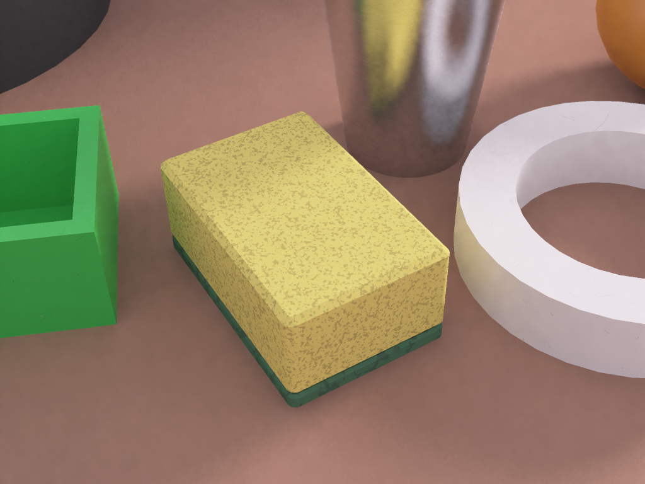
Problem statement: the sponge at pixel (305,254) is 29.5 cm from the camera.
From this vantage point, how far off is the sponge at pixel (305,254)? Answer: The stated value is 29.5 cm.
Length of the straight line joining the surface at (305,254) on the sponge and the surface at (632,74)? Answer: Straight line: 19.4 cm.
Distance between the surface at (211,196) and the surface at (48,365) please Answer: 7.8 cm
